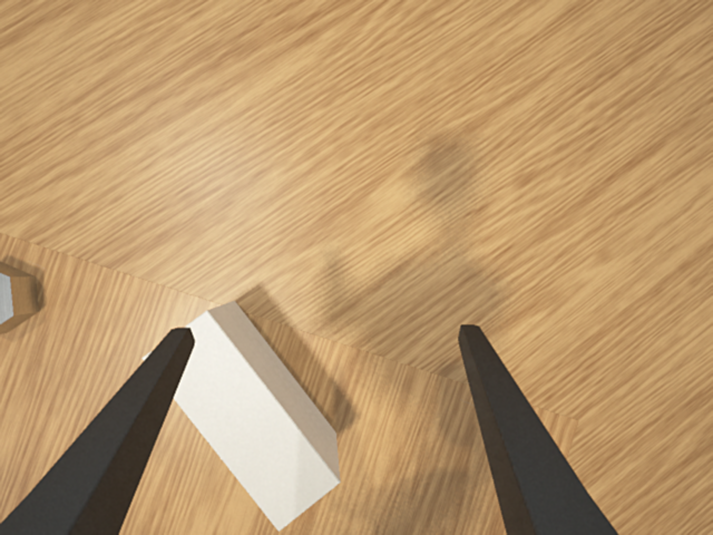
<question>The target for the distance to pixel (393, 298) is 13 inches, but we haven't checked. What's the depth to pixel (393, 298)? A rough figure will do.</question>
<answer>~10 inches</answer>
